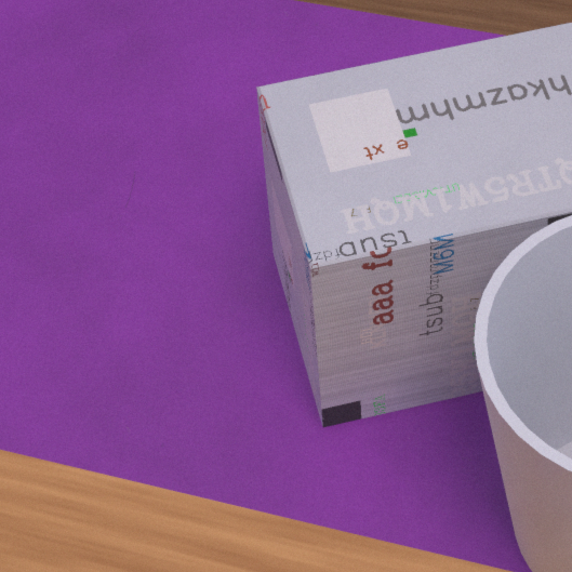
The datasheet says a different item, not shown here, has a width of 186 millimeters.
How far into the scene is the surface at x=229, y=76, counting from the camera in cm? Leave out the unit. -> 65.2
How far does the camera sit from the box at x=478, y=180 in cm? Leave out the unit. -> 52.1
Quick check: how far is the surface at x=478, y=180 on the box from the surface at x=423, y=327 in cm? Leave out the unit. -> 4.5
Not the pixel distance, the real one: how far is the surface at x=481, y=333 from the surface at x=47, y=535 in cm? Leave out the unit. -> 14.7
